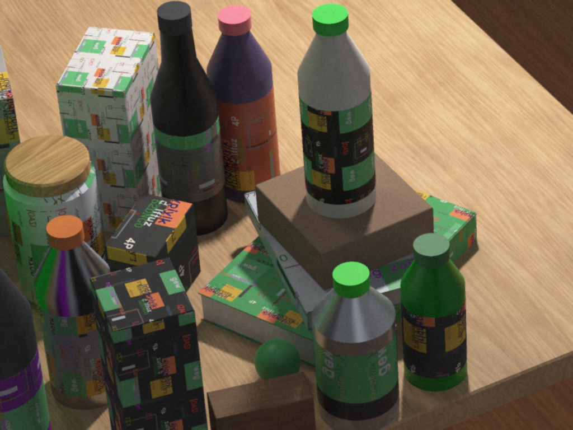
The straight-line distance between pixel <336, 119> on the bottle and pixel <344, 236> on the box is 11 centimeters.
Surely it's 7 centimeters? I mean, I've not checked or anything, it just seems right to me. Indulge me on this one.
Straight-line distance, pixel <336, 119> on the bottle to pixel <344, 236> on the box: 11 centimeters.
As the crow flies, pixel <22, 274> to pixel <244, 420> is 30 centimeters.
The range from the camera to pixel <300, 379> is 206 centimeters.
